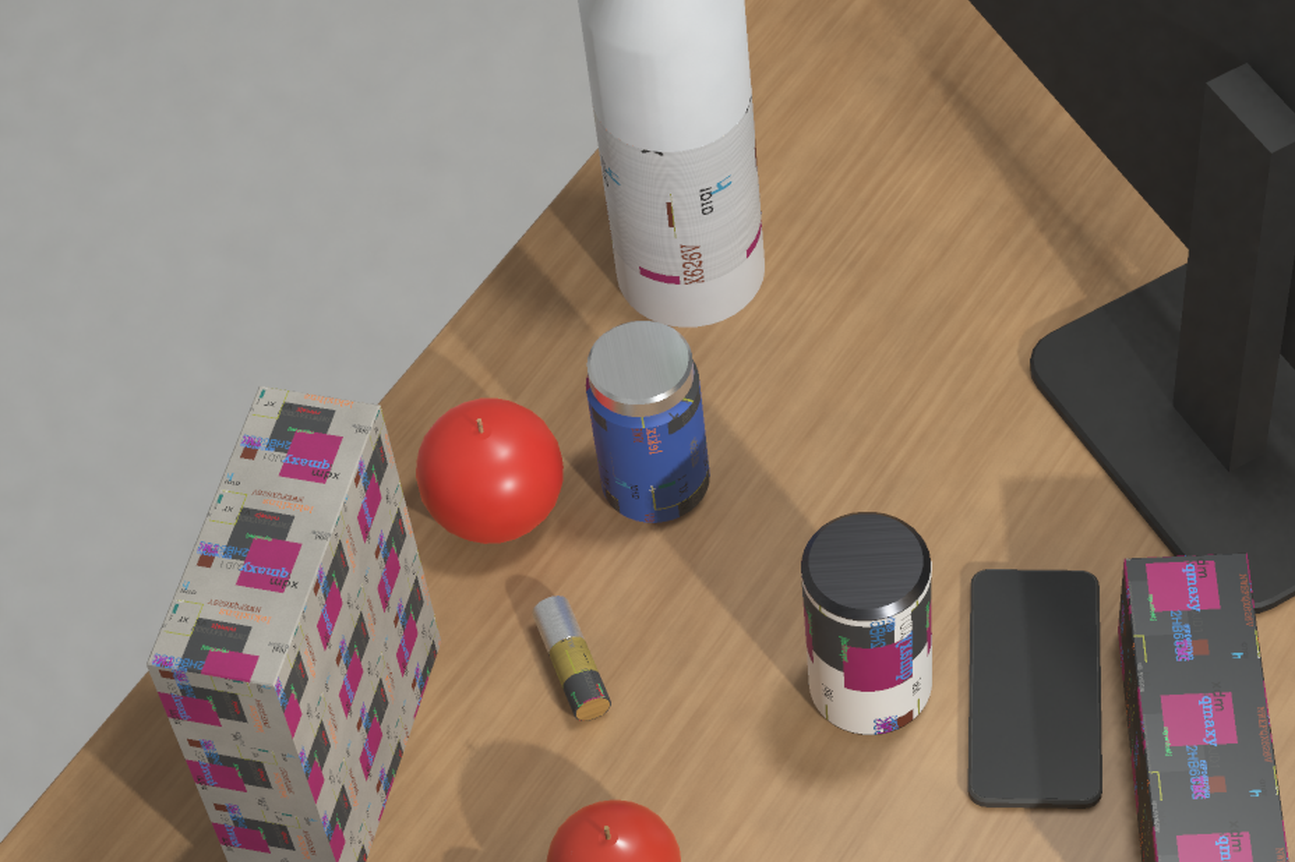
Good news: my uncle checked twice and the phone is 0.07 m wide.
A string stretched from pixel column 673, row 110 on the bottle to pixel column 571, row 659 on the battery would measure 0.3 m.
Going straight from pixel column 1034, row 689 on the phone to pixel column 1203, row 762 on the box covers 0.13 m.
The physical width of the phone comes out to 0.07 m.
